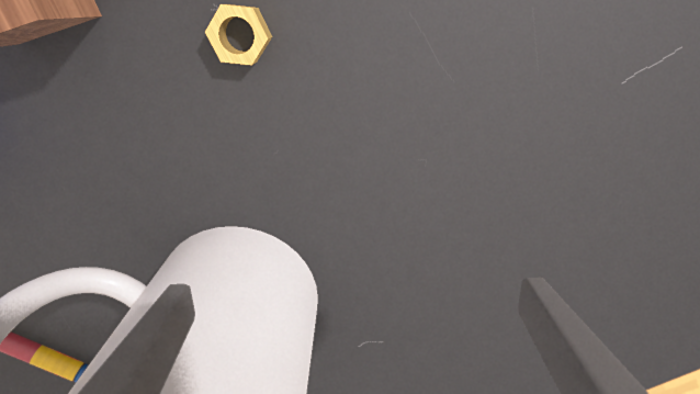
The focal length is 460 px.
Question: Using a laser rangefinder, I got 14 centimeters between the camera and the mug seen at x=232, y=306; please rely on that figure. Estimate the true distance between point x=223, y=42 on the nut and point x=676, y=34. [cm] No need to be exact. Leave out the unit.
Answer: 15

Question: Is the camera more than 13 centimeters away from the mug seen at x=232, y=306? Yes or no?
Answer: Yes

